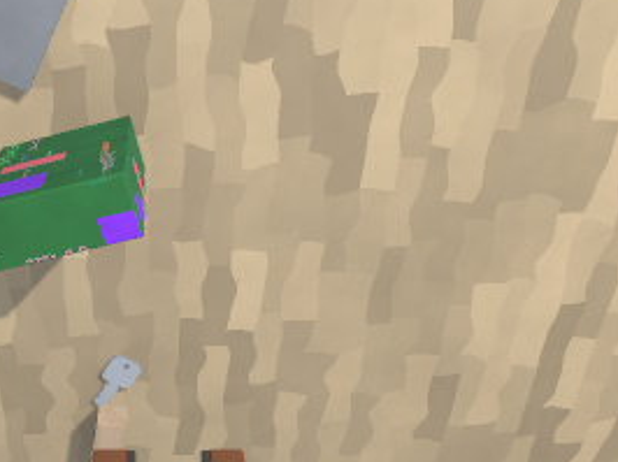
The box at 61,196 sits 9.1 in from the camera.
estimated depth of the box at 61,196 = 9.1 in
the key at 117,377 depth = 14.1 in
